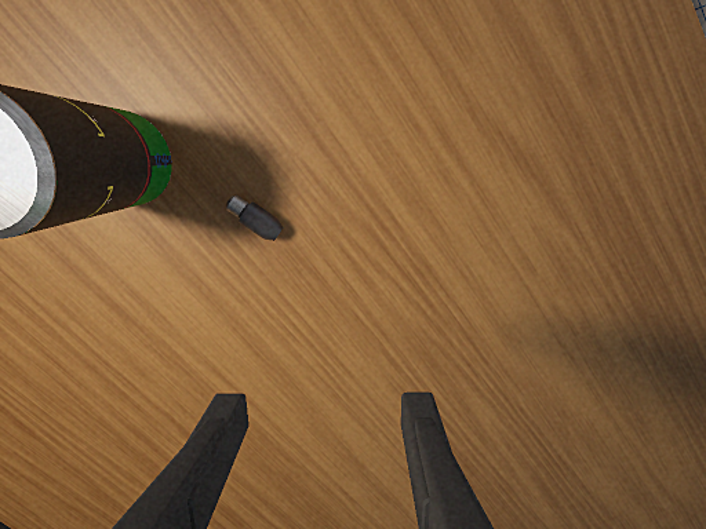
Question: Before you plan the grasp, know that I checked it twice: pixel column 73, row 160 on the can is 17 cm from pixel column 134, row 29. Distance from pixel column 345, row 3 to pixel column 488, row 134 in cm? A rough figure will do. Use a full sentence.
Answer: As the crow flies, pixel column 488, row 134 to pixel column 345, row 3 is 17 cm.

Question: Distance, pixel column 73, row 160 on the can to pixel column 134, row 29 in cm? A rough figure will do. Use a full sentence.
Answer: The 3D distance between pixel column 73, row 160 on the can and pixel column 134, row 29 comes to 17 cm.

